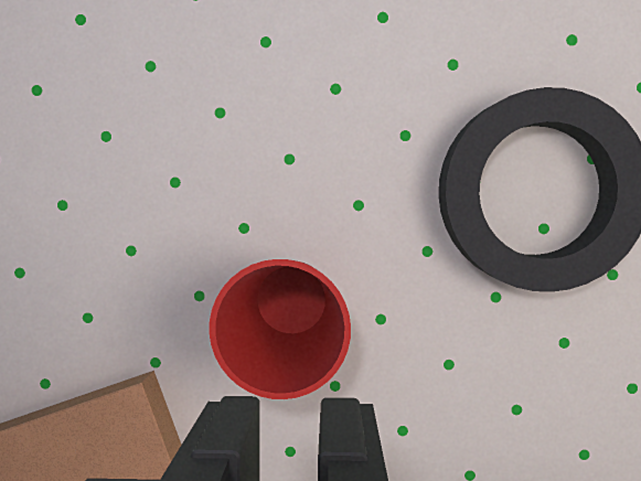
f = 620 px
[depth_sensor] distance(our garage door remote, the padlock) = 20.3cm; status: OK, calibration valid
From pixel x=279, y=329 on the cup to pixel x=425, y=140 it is 14.2cm.
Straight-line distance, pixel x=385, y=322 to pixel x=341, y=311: 9.1cm.
